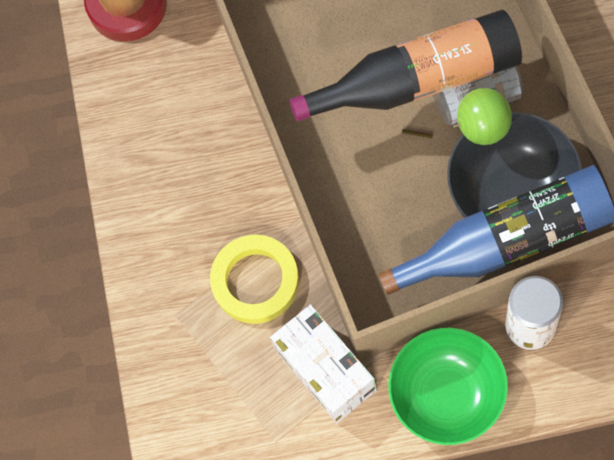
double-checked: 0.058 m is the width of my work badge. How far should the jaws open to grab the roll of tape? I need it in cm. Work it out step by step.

Depth: about 193.4 cm
Edges: (214, 295), (295, 263)
Size in the image = sqrt((295 - 214)^2 + (295 - 263)^2) = 87 px
Focal length: about 1480 px
Physical size = depth * size in the image / focal length = 193.4 * 87 / 1480 = 11.4 cm
